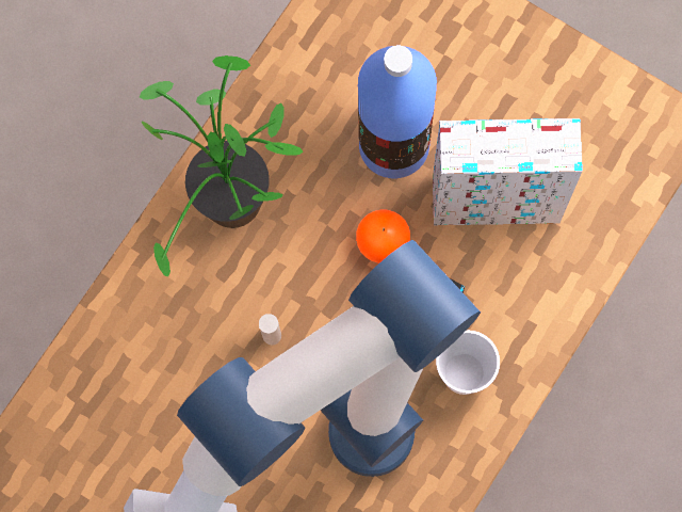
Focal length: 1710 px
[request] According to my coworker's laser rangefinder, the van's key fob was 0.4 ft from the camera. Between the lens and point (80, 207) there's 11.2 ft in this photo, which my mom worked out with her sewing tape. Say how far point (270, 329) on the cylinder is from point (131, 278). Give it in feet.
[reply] 0.8 ft
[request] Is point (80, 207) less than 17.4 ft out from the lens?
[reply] yep
